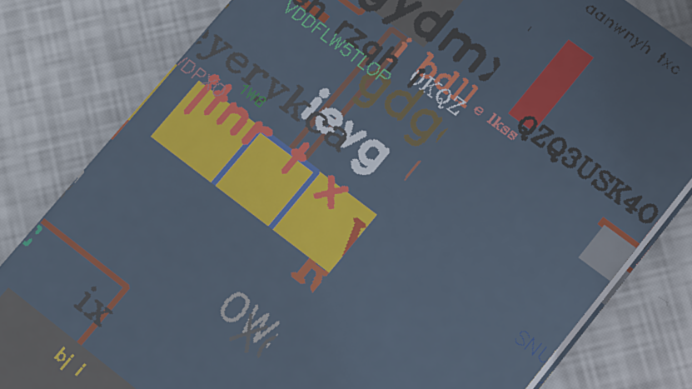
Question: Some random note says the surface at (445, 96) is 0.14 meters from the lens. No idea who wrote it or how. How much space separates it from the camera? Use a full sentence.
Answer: The camera sees the surface at (445, 96) at a depth of 0.671 meters.

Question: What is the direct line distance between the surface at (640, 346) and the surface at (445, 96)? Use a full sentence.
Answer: Going straight from the surface at (640, 346) to the surface at (445, 96) covers 0.101 meters.

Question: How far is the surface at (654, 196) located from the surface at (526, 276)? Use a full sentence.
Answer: Going straight from the surface at (654, 196) to the surface at (526, 276) covers 0.047 meters.

